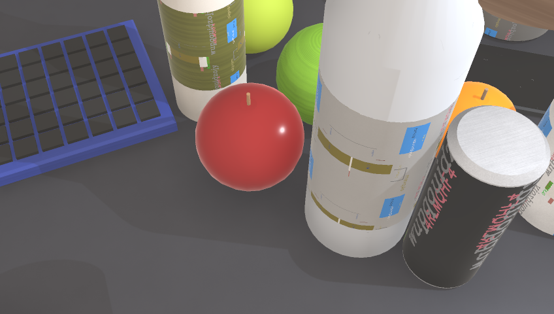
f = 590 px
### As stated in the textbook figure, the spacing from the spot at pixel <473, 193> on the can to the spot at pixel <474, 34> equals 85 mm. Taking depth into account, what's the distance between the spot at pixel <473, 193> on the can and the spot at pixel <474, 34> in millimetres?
85

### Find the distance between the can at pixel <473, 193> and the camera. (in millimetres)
304

